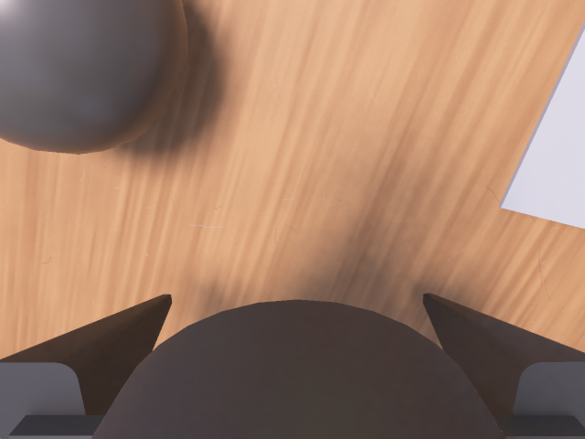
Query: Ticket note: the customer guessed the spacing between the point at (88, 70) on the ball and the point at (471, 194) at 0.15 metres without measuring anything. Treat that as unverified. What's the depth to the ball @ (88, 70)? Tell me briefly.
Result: Roughly 0.079 metres from the viewpoint.
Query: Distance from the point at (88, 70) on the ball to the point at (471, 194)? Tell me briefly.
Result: Roughly 0.133 metres in a straight line.
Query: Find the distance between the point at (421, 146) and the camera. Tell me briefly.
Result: It's 0.139 metres away.
